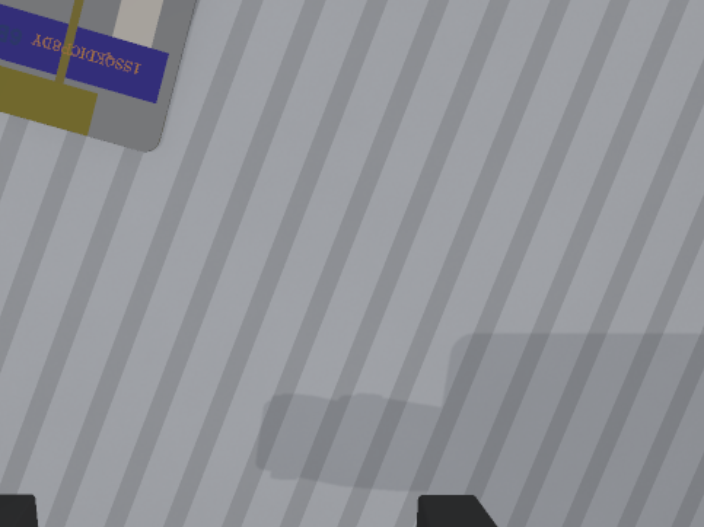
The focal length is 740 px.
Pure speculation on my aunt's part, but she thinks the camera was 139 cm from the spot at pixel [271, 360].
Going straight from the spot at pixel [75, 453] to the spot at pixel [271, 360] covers 5 cm.
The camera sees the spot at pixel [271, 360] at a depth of 16 cm.
